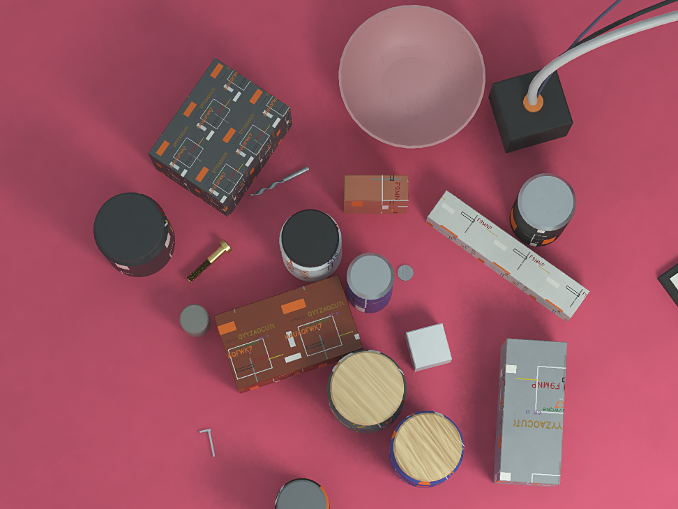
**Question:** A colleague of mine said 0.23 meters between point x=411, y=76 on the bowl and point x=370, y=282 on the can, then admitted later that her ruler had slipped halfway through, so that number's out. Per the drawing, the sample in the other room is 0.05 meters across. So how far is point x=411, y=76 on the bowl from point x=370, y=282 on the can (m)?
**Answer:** 0.3

